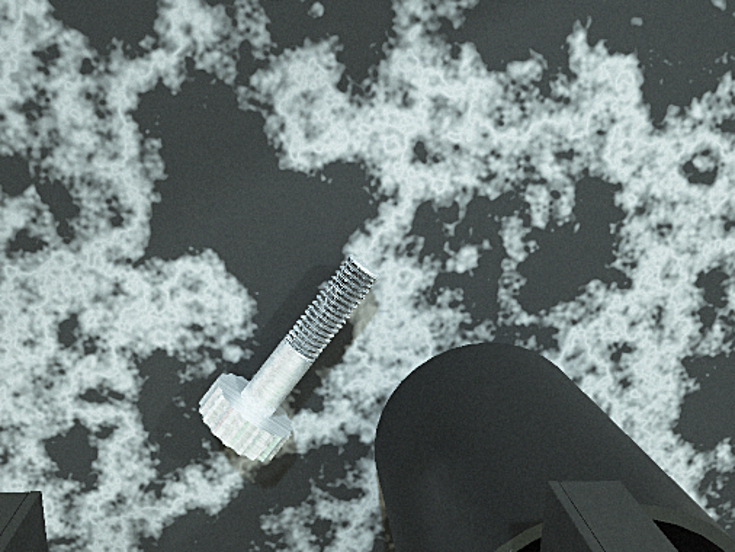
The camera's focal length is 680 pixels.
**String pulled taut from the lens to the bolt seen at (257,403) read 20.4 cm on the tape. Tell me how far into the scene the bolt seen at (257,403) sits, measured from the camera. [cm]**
The bolt seen at (257,403) is at a depth of 20.4 cm.

